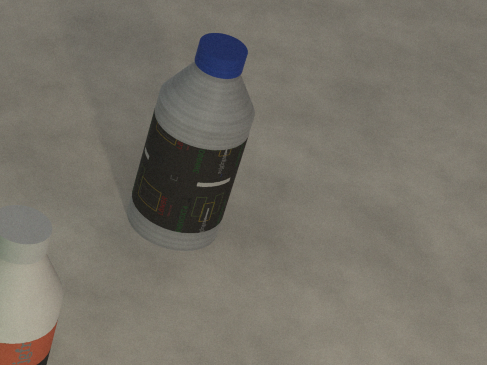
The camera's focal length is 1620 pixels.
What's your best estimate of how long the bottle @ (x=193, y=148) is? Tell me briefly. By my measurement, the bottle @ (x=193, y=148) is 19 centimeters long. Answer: The true length of the bottle @ (x=193, y=148), not its pixel size, is 19 centimeters.
